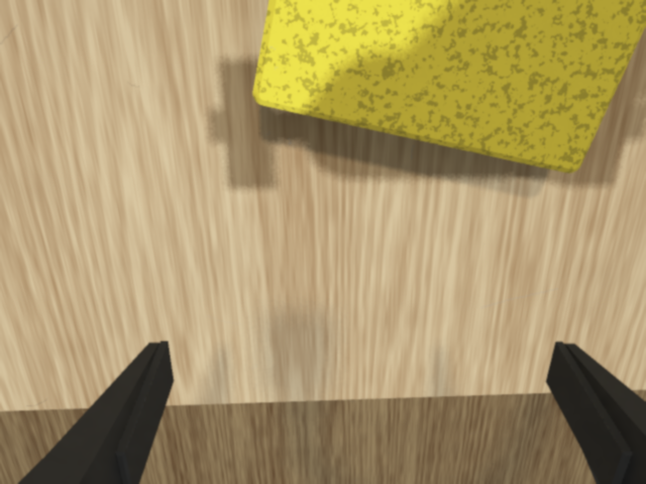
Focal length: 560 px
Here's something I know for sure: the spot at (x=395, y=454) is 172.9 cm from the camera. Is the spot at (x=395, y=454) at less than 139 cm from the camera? No.
